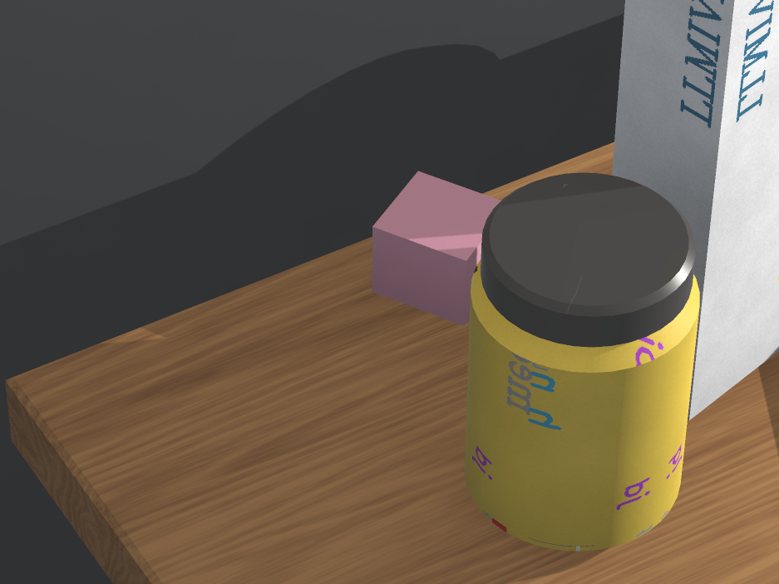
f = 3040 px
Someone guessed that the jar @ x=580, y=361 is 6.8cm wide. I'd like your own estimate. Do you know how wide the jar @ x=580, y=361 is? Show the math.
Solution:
Distance ≈ 82.6 cm
Edges: (468, 355), (692, 368)
Size in pixels = √((692 − 468)² + (368 − 355)²) = 224 px
Real size = distance × size in pixels ÷ focal length = 82.6 × 224 ÷ 3040 = 6.1 cm
